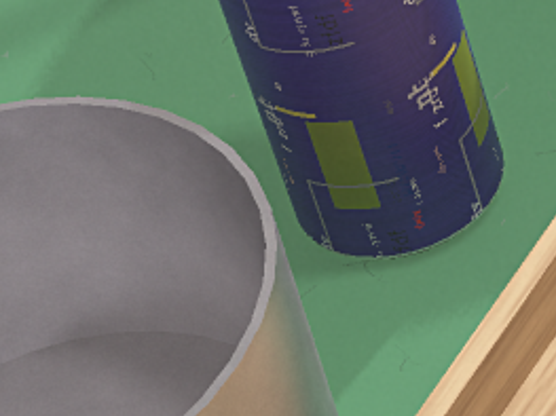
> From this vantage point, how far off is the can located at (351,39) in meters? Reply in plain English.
The distance between the lens and the can located at (351,39) is 1.027 metres.
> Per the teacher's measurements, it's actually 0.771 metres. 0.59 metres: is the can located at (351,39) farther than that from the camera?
Yep.
